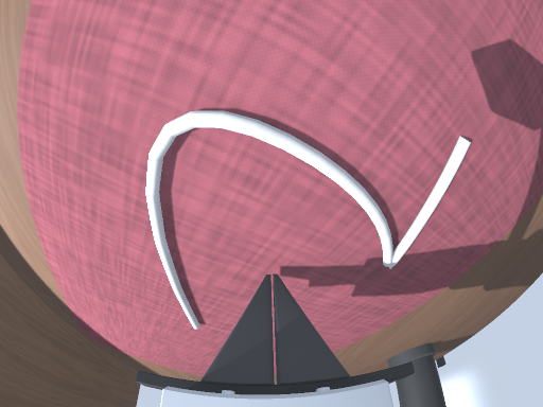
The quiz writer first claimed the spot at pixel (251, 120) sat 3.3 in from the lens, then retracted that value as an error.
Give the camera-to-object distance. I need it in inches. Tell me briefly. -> 2.9 in, roughly.
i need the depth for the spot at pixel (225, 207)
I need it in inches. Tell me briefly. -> About 4 in.
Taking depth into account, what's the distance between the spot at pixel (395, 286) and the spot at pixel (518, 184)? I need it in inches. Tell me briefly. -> I'd say 4.5 in.
